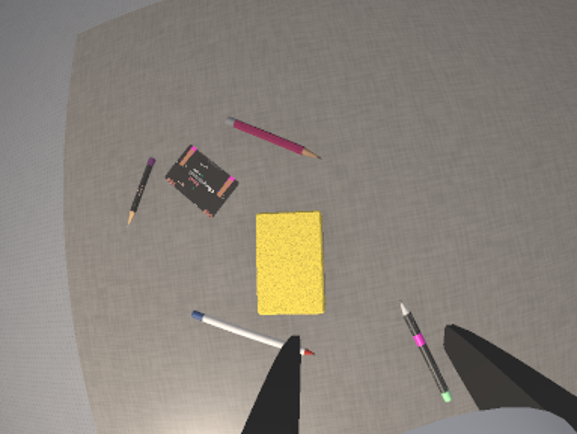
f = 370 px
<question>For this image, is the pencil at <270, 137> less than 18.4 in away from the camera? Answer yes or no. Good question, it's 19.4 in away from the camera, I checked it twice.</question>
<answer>no</answer>
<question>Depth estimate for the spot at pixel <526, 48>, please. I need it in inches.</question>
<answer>~18.7 in</answer>
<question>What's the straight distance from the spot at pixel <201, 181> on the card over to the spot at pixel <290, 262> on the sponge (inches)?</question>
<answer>~7 in</answer>
